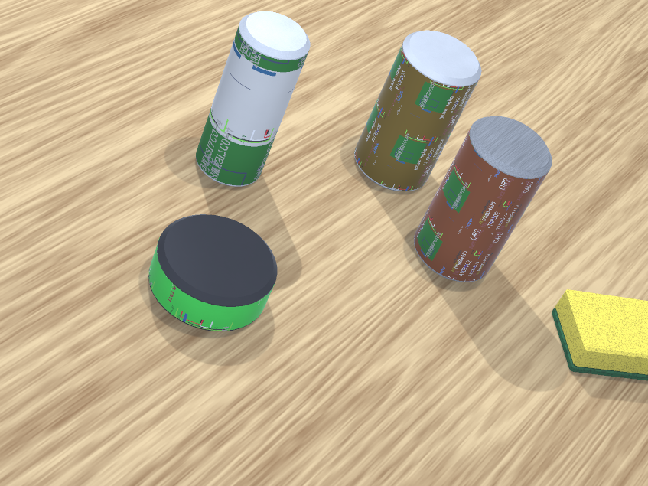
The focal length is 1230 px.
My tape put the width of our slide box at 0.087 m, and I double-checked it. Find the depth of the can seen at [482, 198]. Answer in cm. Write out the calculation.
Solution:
Real size ≈ 6.4 cm
Edges: (444, 179), (518, 219)
Apparent size = √((518 − 444)² + (219 − 179)²) = 84 px
Depth = focal length × real size / apparent size = 1230 × 6.4 / 84 = 93.7 cm
